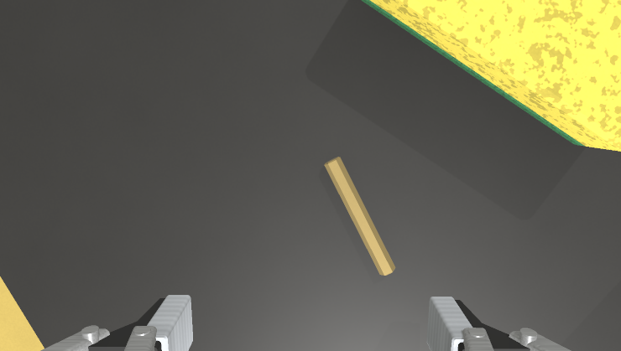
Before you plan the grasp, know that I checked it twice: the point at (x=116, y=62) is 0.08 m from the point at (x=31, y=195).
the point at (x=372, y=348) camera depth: 0.22 m
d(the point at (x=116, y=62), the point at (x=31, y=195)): 0.08 m
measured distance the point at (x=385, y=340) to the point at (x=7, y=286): 0.2 m
